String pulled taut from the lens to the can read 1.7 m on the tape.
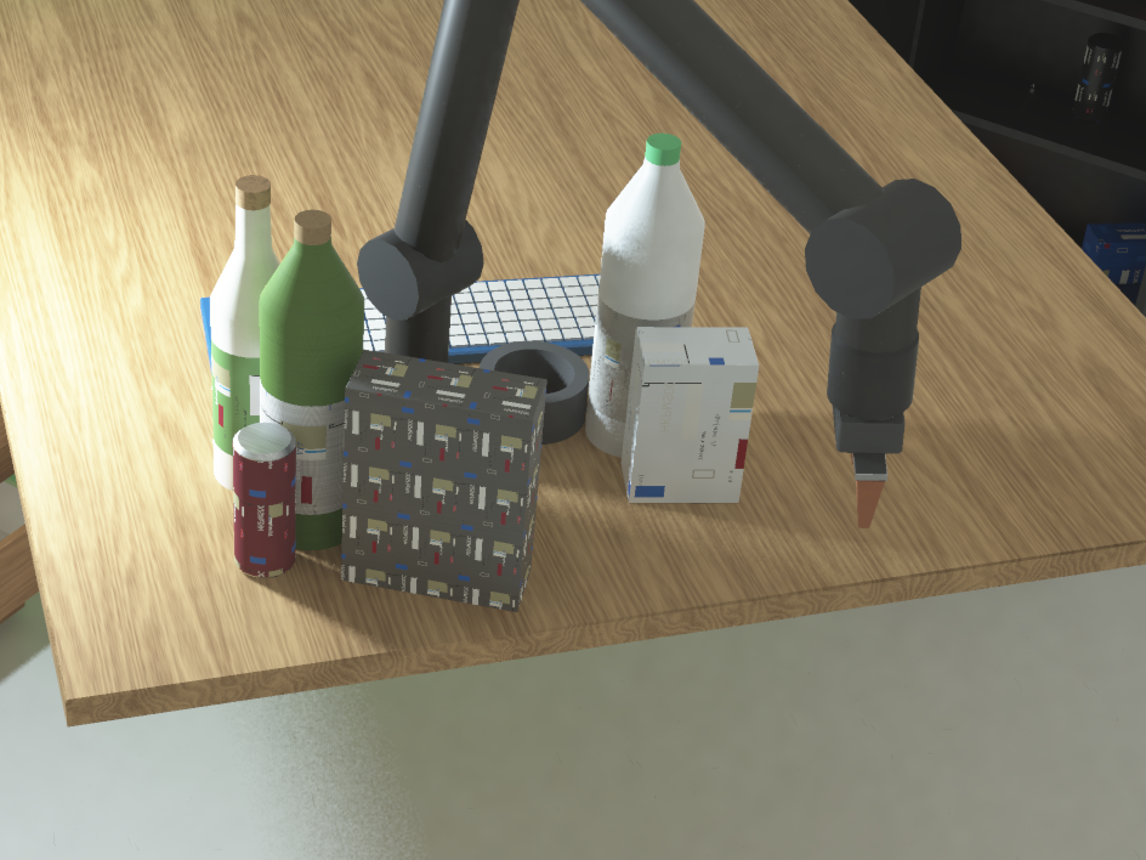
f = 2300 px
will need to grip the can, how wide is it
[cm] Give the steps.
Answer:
Distance from the camera = 170.0 cm, as given
Edge pixels: (233, 500), (295, 500)
Size in pixels = 295 - 233 = 62 px
Real size = distance from the camera * size in pixels / focal length = 170.0 * 62 / 2300 = 4.6 cm
